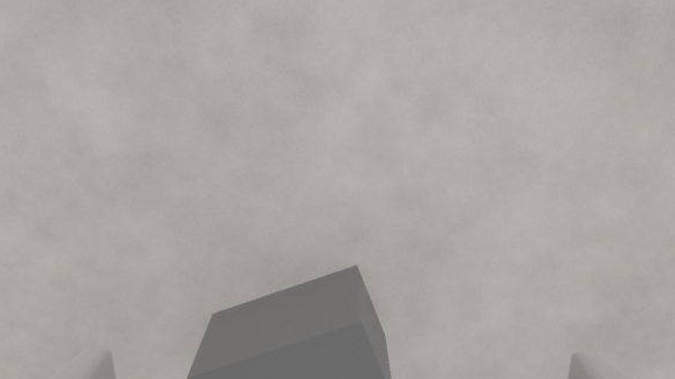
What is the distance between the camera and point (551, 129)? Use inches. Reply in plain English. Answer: 11 inches or so.
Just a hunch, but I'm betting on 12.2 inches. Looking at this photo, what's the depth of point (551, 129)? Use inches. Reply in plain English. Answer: Roughly 11 inches from the viewpoint.
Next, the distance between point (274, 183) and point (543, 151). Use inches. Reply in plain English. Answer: My estimate is 5.4 inches.
